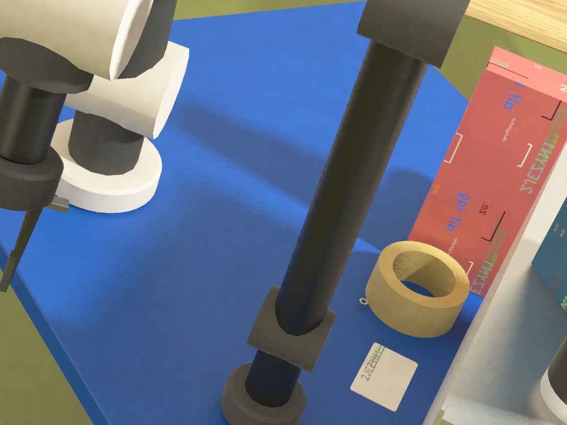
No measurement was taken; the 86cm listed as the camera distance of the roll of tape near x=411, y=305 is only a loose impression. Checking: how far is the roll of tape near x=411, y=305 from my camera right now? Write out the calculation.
True span ≈ 10.6 cm
Edges: (374, 268), (459, 310)
Apparent span = √((459 - 374)² + (310 - 268)²) = 95 px
Focal length ≈ 1360 px
Depth = focal length × true span / apparent span = 1360 × 10.6 / 95 = 151.7 cm
